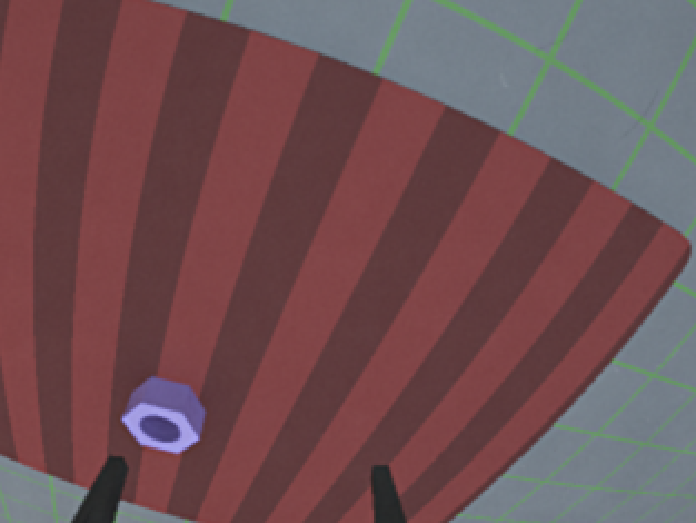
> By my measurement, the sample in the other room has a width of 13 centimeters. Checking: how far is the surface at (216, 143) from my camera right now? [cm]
12.1
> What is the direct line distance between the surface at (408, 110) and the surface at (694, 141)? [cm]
9.4
